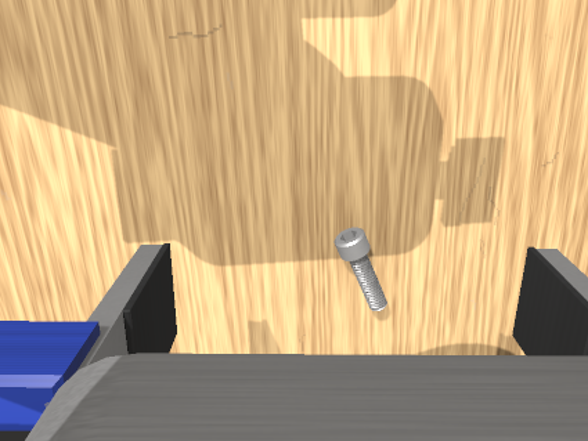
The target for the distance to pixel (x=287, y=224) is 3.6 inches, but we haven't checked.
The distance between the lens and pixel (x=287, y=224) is 5.7 inches.
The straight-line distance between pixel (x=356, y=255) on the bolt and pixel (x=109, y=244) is 2.7 inches.
